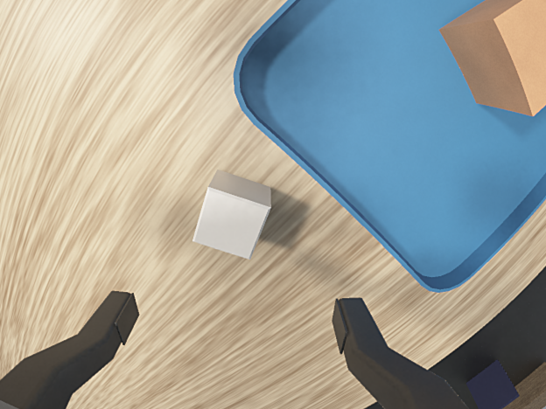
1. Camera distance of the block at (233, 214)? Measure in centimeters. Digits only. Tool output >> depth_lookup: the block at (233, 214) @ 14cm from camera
14
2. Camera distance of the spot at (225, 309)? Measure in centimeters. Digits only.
20
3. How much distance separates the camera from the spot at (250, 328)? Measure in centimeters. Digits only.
20.7
